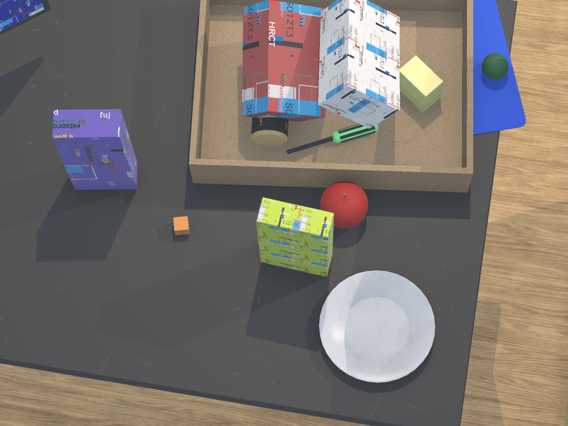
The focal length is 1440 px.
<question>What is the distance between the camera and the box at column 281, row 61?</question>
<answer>The camera sees the box at column 281, row 61 at a depth of 2 meters.</answer>
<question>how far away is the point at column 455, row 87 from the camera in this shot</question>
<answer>Measured from the camera, the point at column 455, row 87 is 2.1 meters away.</answer>
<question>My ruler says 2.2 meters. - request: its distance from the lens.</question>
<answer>Relative to the camera, the point at column 455, row 87 sits at a depth of 2.2 meters.</answer>
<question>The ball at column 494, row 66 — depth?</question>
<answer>The ball at column 494, row 66 has a depth from the camera of 2.2 meters.</answer>
